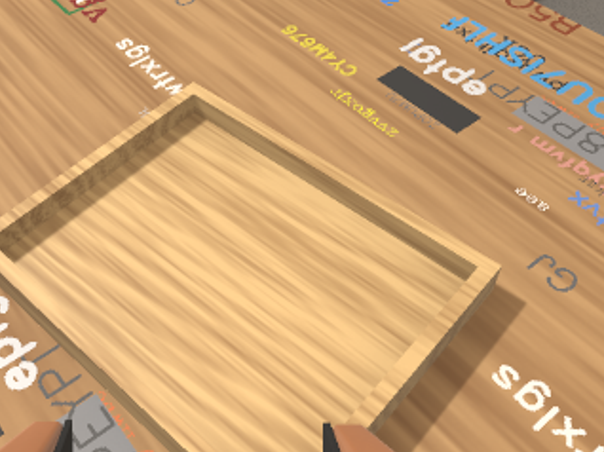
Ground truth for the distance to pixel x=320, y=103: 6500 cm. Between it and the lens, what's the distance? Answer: That 6500 cm doesn't fit this picture. I'd estimate 28.9 cm.
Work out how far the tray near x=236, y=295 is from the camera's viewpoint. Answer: Somewhere near 23 cm.
